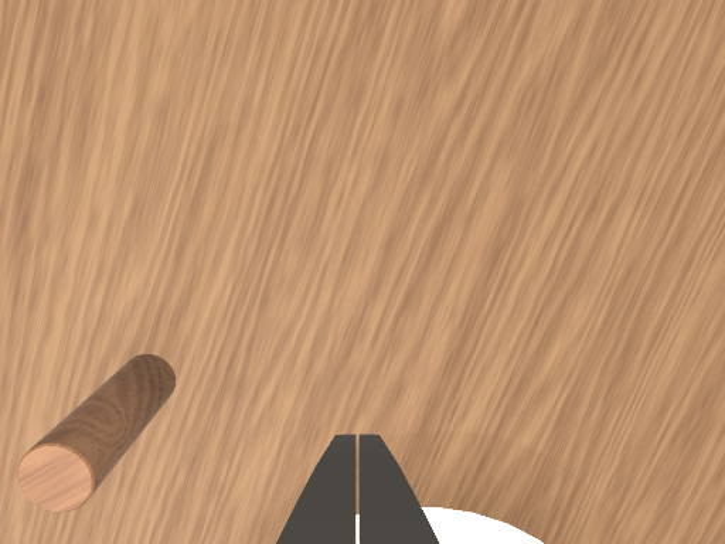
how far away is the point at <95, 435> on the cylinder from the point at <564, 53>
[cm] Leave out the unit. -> 23.4
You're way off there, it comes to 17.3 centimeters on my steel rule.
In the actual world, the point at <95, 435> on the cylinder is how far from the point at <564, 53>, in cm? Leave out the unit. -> 17.3
